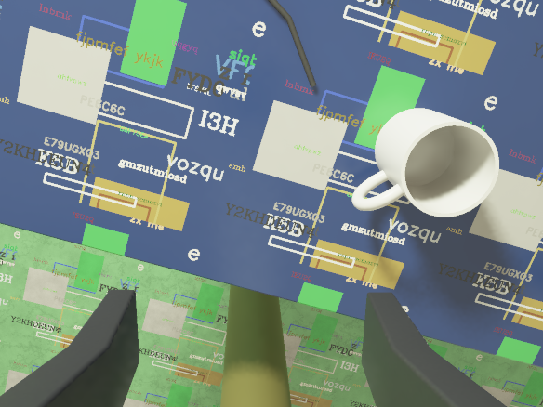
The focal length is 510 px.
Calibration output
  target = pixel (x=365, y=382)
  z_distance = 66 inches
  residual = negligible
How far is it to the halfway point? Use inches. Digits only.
33
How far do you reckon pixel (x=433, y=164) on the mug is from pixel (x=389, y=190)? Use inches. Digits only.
3.7
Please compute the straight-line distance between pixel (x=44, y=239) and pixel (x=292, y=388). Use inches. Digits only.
36
